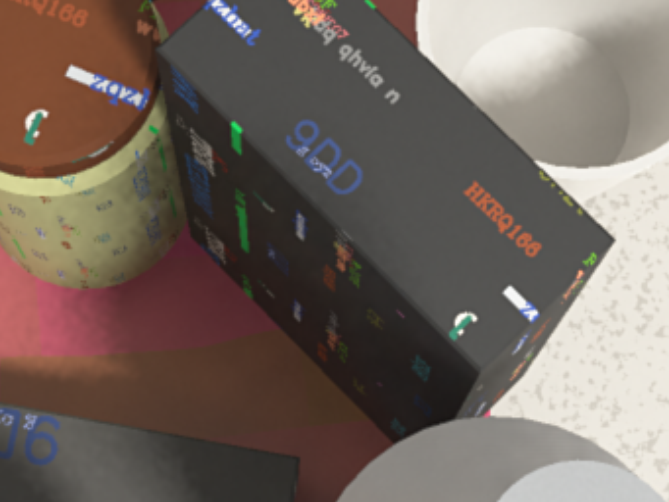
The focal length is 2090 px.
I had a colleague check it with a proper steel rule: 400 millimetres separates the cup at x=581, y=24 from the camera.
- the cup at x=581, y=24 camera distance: 400 millimetres
